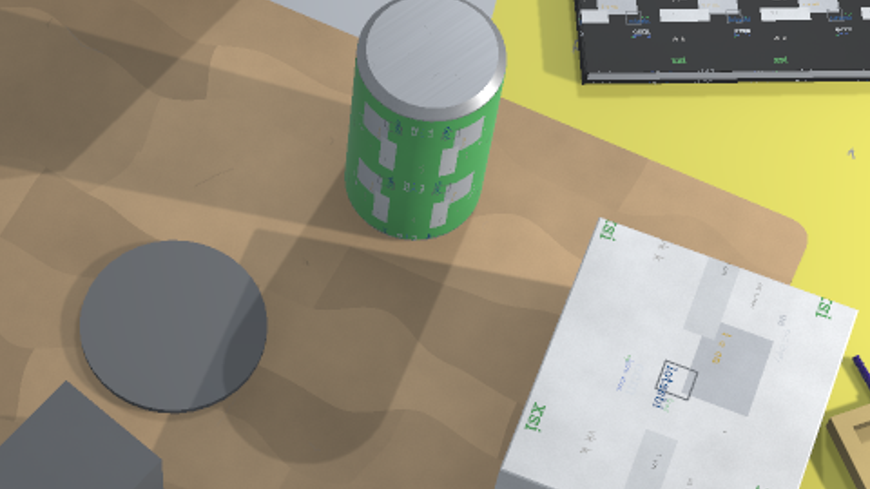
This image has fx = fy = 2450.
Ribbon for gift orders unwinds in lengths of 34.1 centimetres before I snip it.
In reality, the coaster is 8.6 centimetres wide.
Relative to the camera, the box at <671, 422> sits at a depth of 104.4 centimetres.
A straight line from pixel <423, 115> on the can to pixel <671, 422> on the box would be 16.9 centimetres long.
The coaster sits 114 centimetres from the camera.
